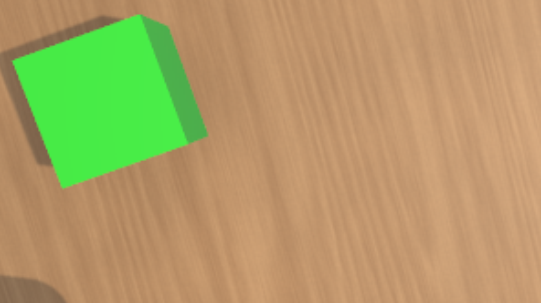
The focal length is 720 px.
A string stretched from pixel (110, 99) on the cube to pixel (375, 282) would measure 0.07 meters.
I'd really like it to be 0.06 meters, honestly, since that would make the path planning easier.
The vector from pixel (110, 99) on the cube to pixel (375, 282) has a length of 0.07 meters.
